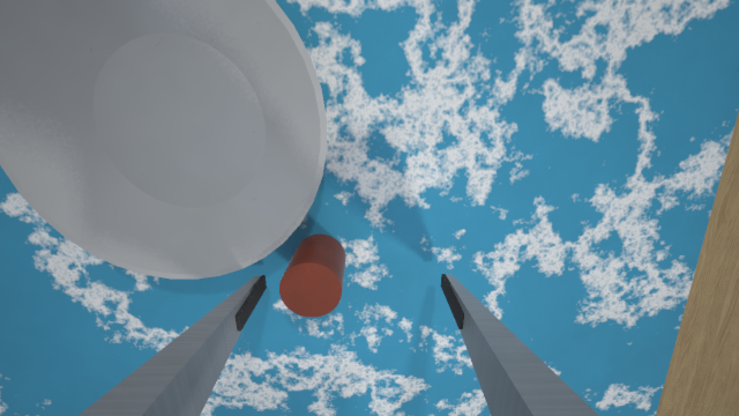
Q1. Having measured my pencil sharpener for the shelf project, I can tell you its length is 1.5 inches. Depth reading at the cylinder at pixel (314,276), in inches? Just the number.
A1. 5.5

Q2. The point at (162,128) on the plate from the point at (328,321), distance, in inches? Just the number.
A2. 5.5

